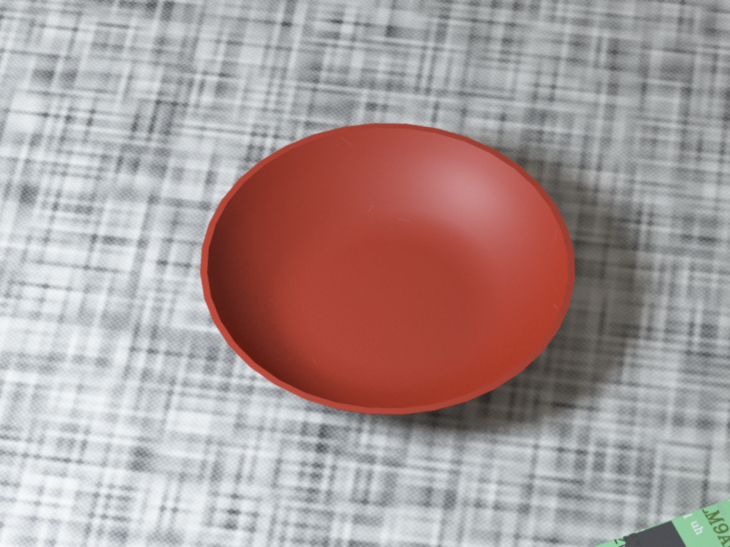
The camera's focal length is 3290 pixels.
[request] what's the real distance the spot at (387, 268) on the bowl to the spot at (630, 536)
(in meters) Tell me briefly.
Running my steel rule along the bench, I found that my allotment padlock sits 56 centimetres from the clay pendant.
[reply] Around 0.19 m.
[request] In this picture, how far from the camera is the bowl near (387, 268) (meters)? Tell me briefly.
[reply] Roughly 1.43 m.
